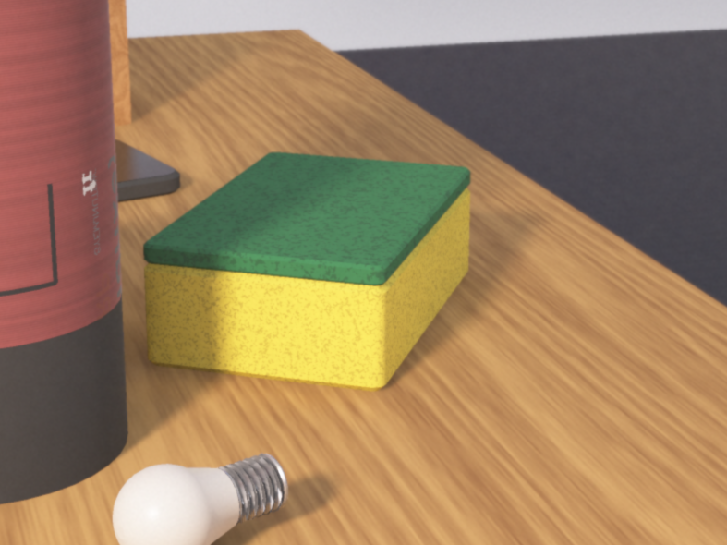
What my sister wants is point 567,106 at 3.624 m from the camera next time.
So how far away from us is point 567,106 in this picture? 4.549 m.
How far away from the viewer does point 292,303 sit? 0.455 m.
